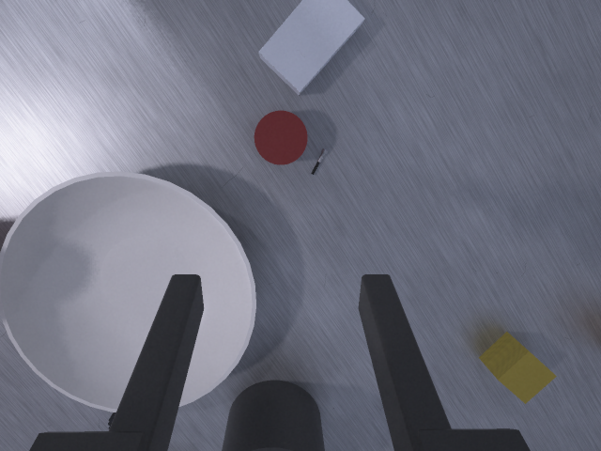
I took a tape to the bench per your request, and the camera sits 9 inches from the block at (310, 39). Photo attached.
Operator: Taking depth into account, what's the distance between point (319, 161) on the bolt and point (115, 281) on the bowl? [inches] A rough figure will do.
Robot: 6 inches
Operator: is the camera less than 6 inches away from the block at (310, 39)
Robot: no
